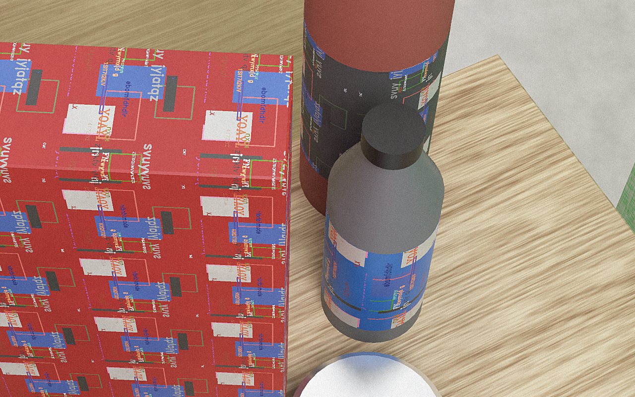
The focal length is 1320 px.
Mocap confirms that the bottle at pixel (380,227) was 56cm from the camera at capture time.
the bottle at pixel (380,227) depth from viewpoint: 56cm
